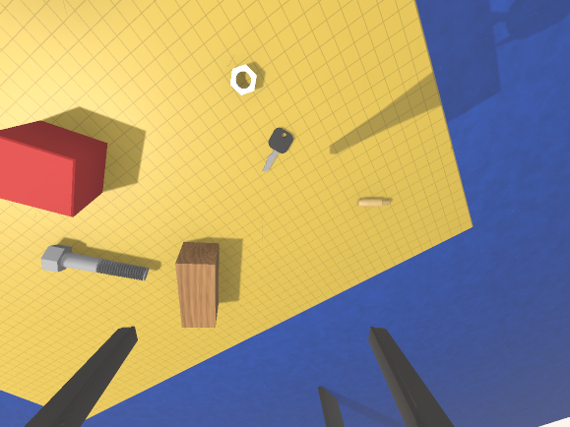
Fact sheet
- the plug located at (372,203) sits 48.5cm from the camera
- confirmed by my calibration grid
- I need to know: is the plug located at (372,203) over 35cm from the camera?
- Yes
